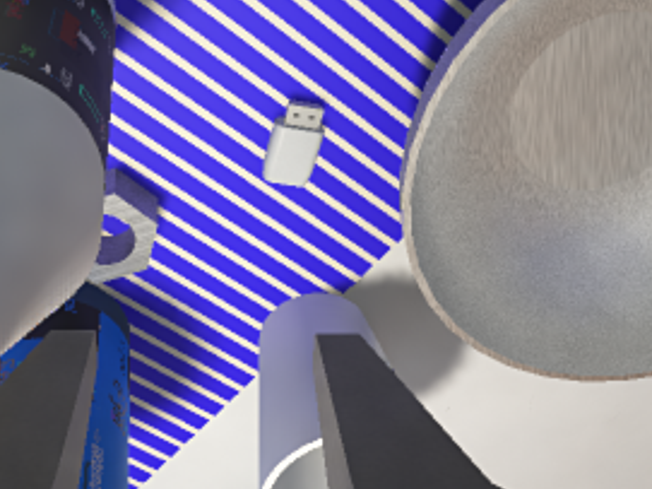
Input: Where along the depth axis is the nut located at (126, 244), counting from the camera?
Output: 35.5 cm
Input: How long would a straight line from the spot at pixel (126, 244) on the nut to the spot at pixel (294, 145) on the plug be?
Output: 8.1 cm
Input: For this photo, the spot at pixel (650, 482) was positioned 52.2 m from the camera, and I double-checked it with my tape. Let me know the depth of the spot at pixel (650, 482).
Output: 52.2 m can't be right. It looks like about 52.2 cm.
